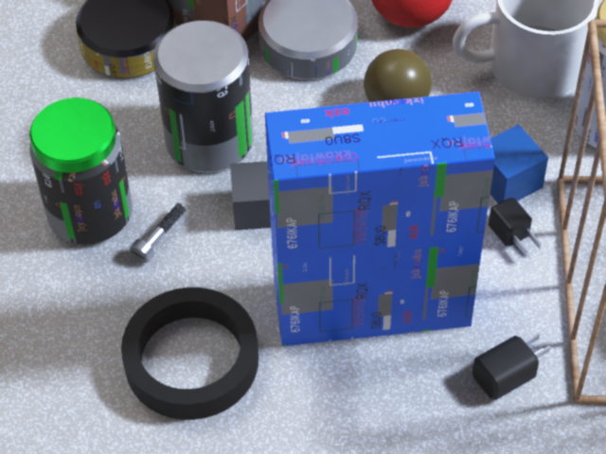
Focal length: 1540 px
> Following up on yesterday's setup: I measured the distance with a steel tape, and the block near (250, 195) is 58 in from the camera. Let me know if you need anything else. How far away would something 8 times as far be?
That would be 464 in.
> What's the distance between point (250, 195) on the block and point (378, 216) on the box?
I get 9 in.
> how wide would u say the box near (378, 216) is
7.1 in wide.
